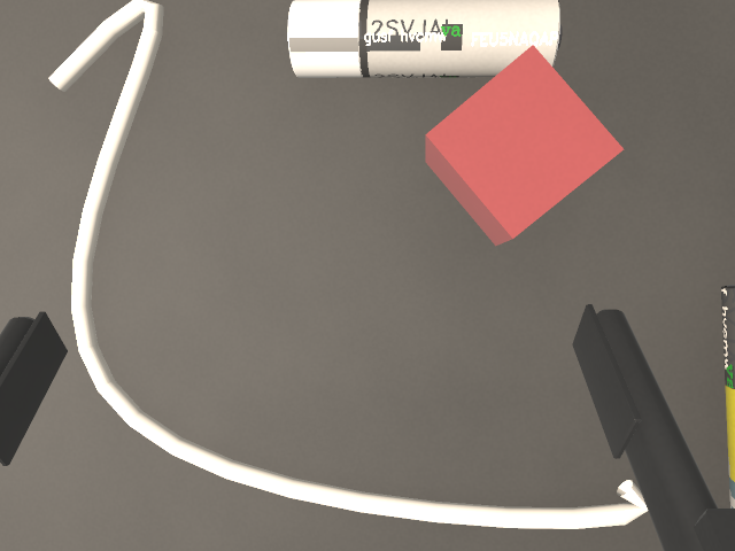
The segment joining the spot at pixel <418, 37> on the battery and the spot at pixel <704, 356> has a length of 8.3 centimeters.
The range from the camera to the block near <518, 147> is 9.2 centimeters.
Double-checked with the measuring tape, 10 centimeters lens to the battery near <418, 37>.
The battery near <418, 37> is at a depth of 10 centimeters.
